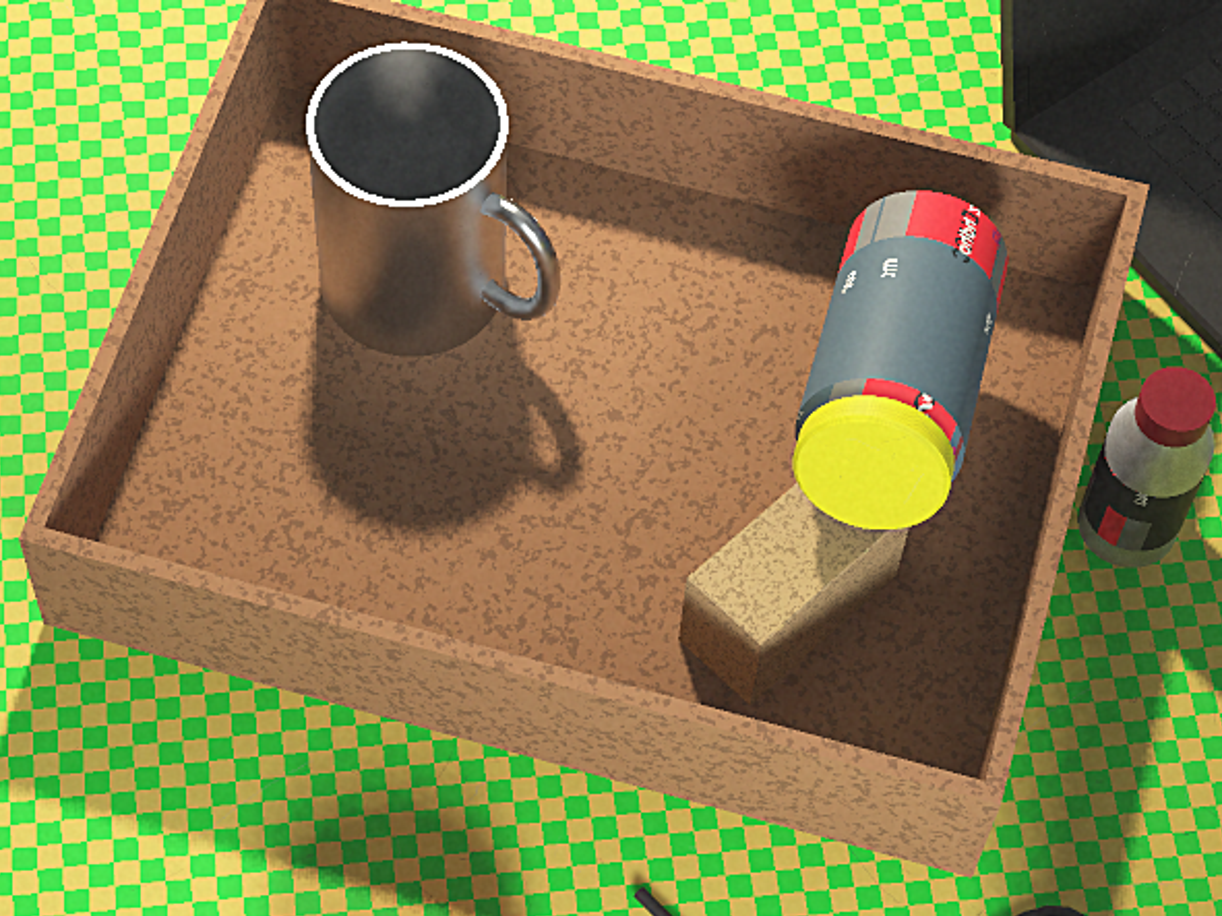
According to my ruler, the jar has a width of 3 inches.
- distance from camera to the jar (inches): 52
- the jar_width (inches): 3
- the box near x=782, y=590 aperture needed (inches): 4
